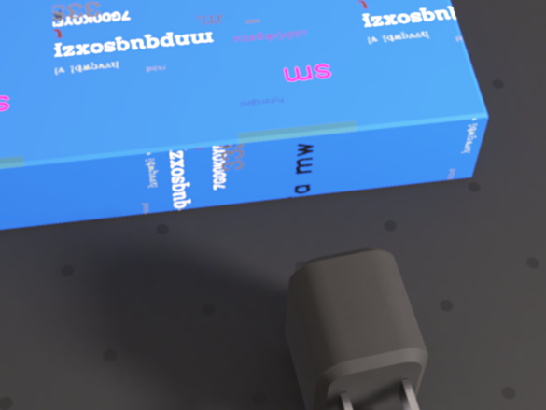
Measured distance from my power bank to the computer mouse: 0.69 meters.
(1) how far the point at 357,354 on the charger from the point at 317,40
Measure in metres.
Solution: My estimate is 0.089 meters.
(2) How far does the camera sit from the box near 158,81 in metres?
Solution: Depth: 0.272 meters.
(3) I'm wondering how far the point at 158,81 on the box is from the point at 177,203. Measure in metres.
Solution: Looks like 0.03 meters.
